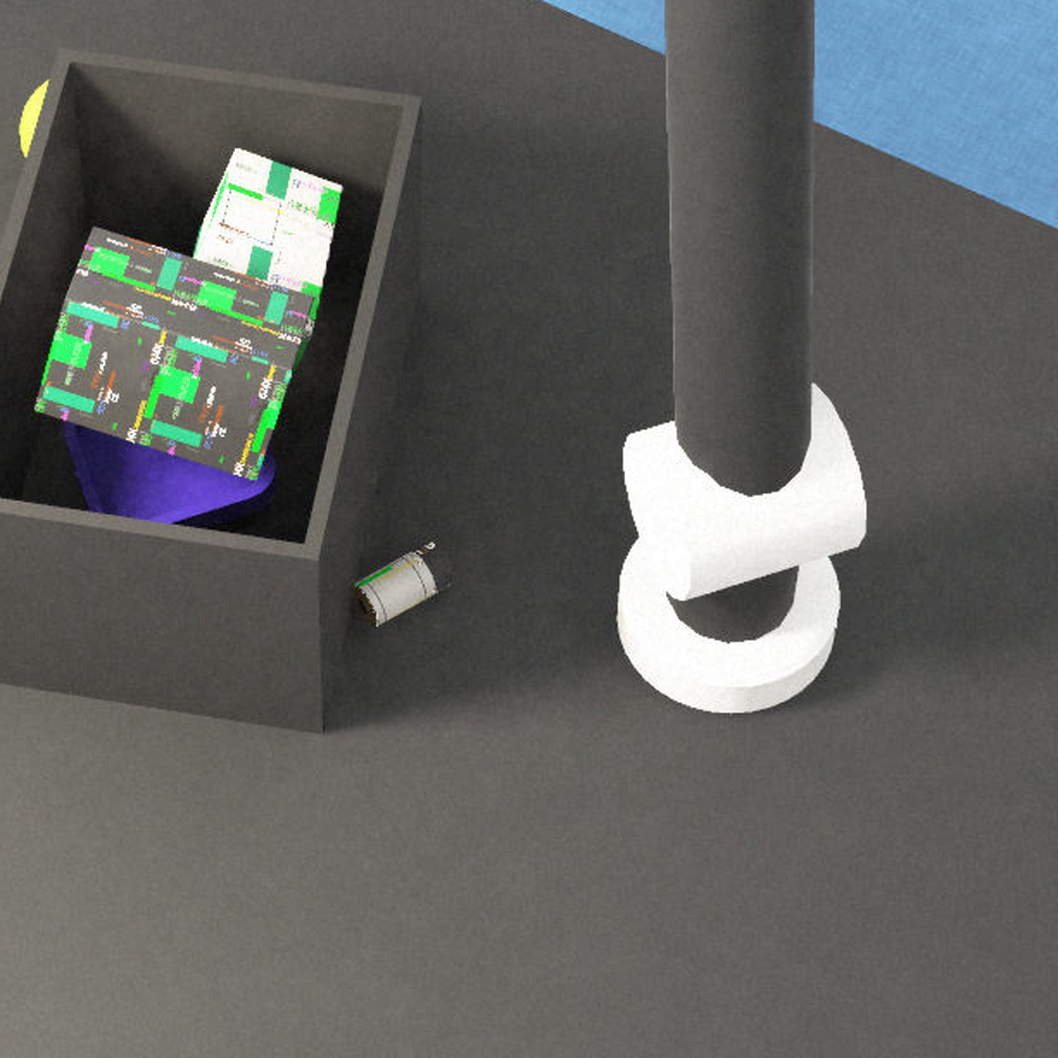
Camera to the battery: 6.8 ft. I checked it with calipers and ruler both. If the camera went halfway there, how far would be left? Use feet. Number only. 3.4
